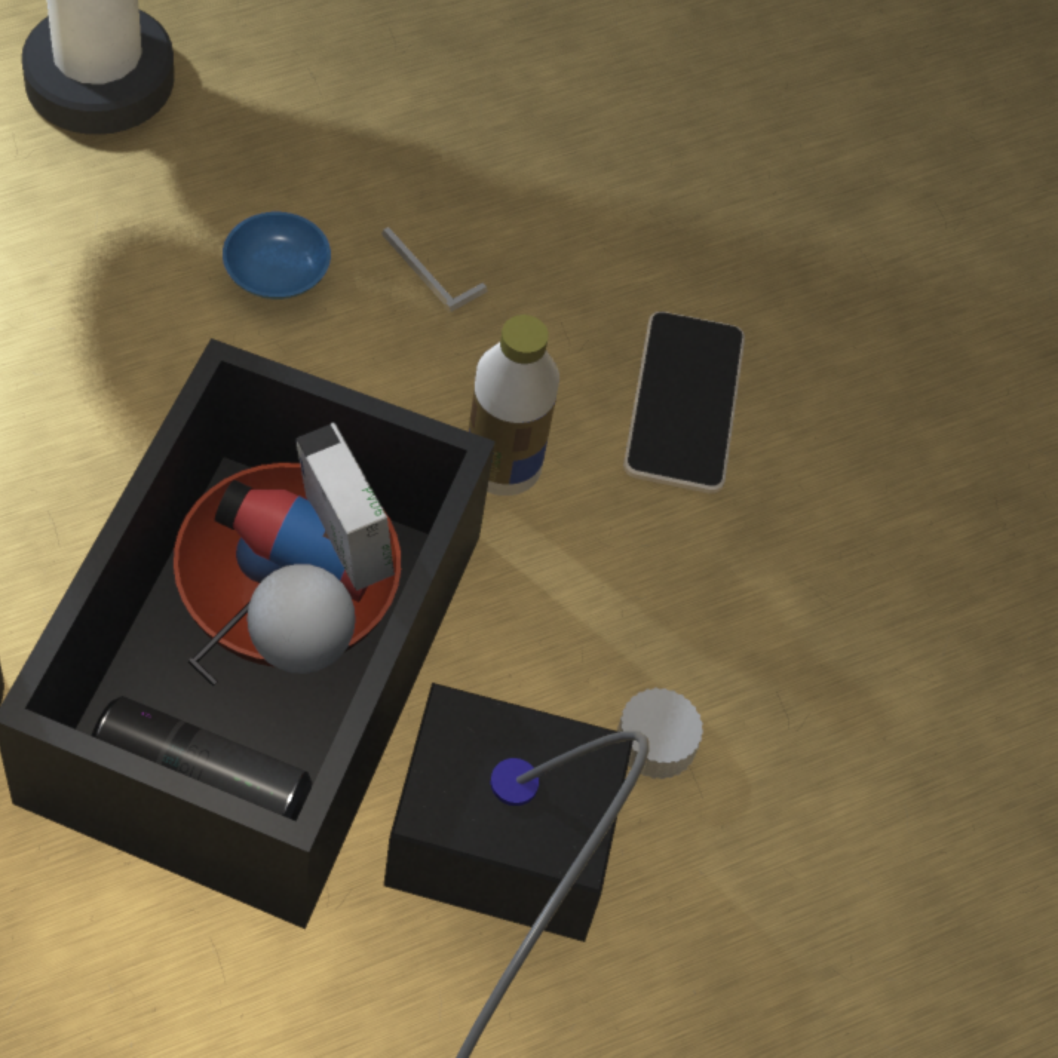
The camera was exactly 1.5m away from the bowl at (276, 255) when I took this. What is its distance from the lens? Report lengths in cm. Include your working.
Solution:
Distance from the camera ≈ 150.0 cm (your figure)
So the depth is 150.0 cm.
